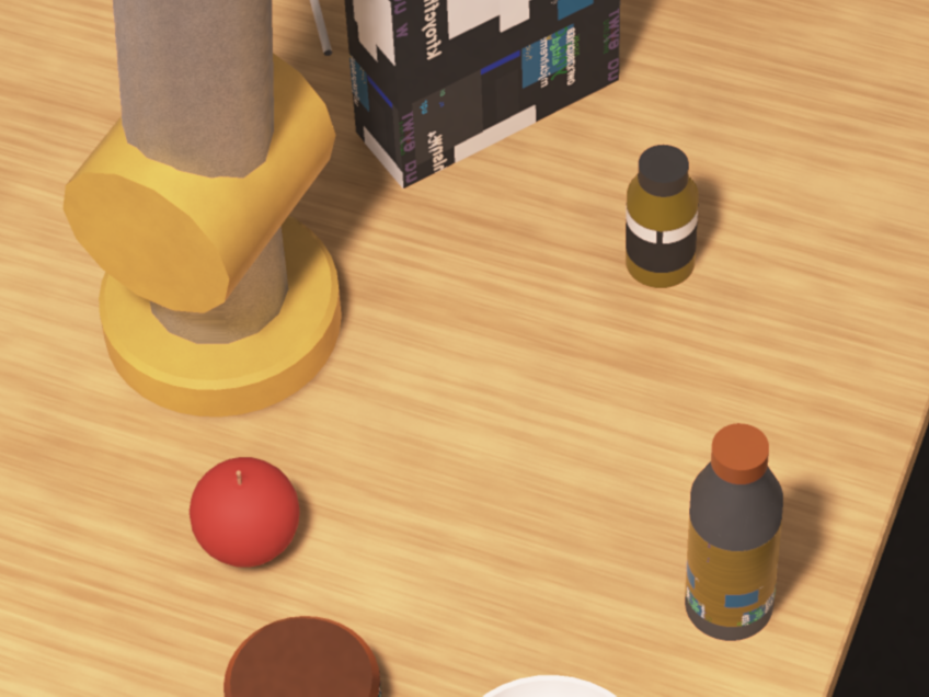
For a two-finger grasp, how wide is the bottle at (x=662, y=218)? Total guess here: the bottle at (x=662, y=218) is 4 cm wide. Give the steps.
Distance: about 177.8 cm
Opposite edges: (625, 214), (697, 217)
Span in pixels = sqrt((697 - 625)^2 + (217 - 214)^2) = 72 px
Focal length: about 2990 px
Actual span = distance * span in pixels / focal length = 177.8 * 72 / 2990 = 4.3 cm
